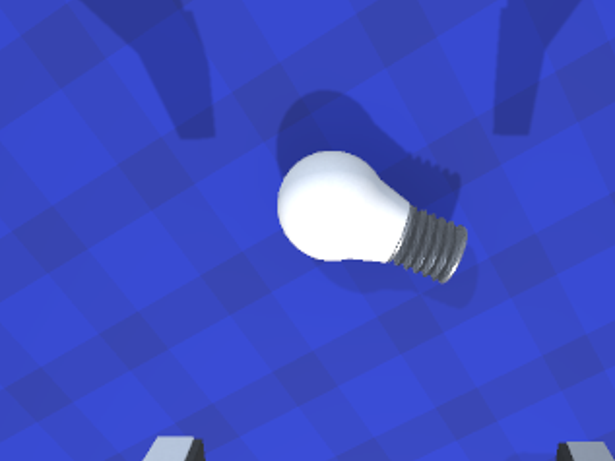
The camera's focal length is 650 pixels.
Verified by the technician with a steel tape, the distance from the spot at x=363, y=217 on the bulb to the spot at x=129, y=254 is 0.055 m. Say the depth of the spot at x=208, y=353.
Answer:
It's 0.149 m away.
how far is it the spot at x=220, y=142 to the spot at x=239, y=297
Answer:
I get 0.034 m.
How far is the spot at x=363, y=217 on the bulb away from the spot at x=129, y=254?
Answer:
0.055 m, going by the figure you gave.
